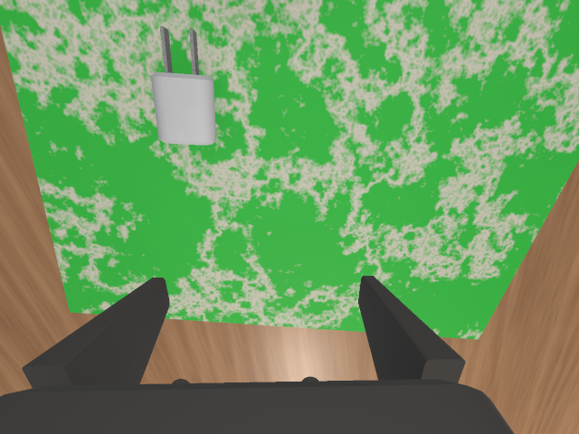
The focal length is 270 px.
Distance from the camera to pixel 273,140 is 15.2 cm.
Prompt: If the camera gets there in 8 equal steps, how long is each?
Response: 1.9 cm

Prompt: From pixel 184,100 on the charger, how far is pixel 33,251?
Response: 14.6 cm

